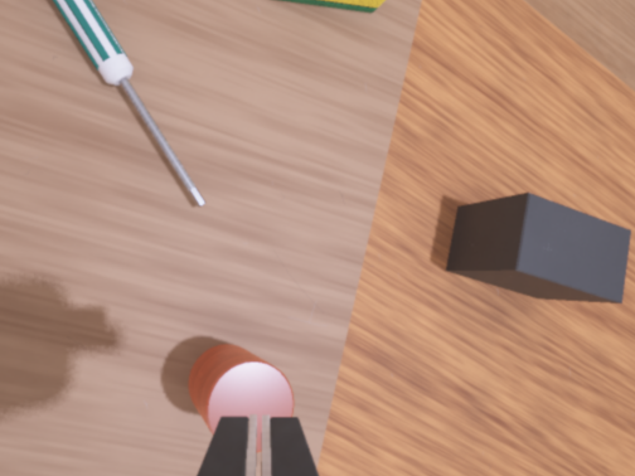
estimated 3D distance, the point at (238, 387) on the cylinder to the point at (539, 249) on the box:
17.1 centimeters
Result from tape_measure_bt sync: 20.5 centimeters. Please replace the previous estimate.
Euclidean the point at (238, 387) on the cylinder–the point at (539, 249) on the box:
20.5 centimeters
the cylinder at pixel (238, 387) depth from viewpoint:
26.2 centimeters
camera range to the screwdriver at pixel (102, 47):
29.2 centimeters
